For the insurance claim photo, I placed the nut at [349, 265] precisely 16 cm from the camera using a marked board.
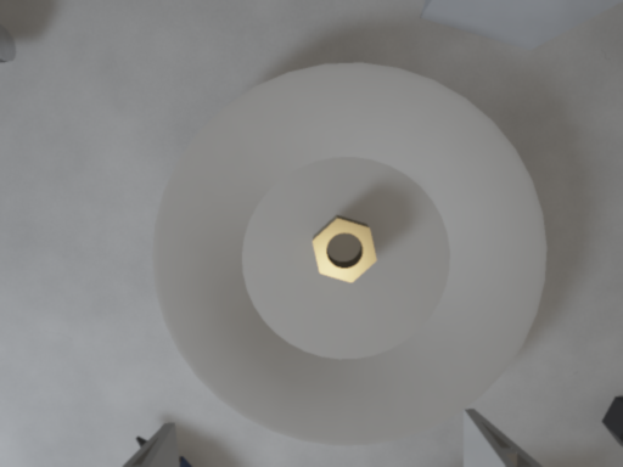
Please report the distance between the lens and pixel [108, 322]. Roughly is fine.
18 cm
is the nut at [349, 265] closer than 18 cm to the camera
yes
